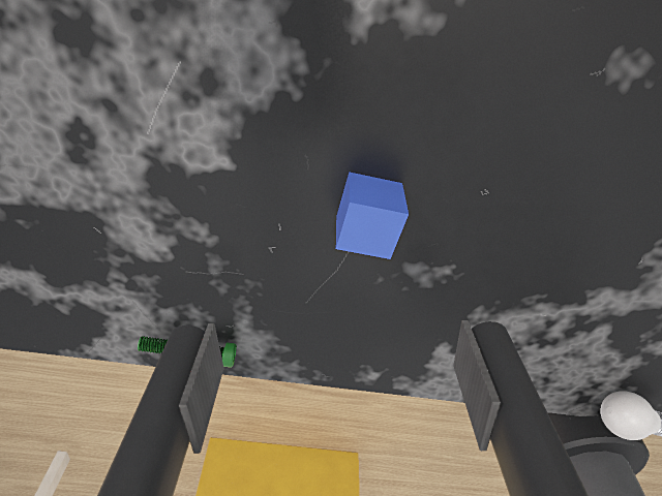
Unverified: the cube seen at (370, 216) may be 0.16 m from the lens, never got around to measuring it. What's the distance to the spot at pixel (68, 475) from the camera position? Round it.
1.93 m
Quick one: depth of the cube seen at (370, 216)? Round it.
0.19 m
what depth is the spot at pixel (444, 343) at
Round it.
0.29 m
